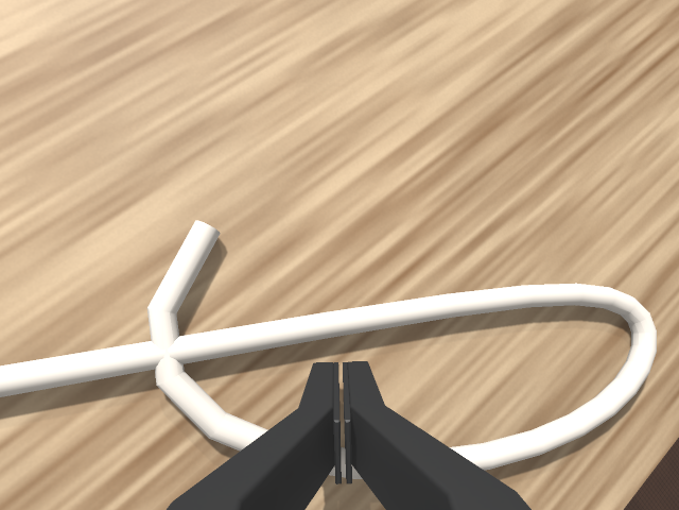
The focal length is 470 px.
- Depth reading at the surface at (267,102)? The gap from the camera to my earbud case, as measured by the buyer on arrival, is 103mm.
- 125mm
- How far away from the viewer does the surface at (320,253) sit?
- 122mm
